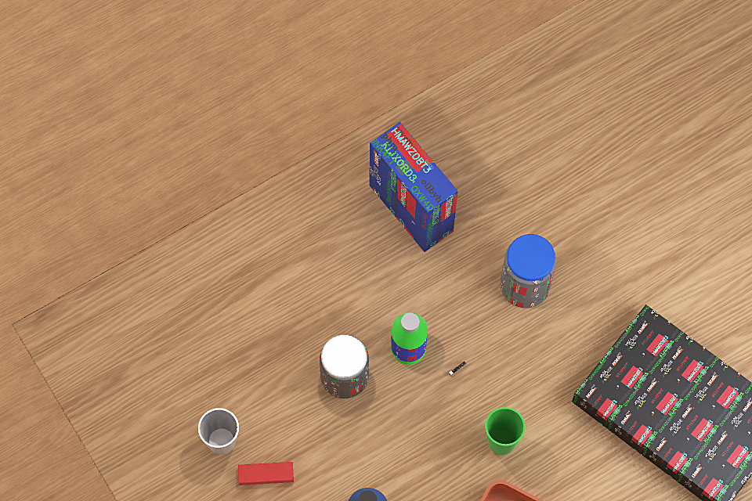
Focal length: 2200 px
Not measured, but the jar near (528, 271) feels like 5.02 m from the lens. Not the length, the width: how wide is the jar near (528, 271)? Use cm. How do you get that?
Distance ≈ 367.1 cm
Opposite edges: (503, 264), (552, 277)
Size in pixels = √((552 − 503)² + (277 − 264)²) = 51 px
Physical size = distance × size in pixels ÷ focal length = 367.1 × 51 ÷ 2200 = 8.5 cm
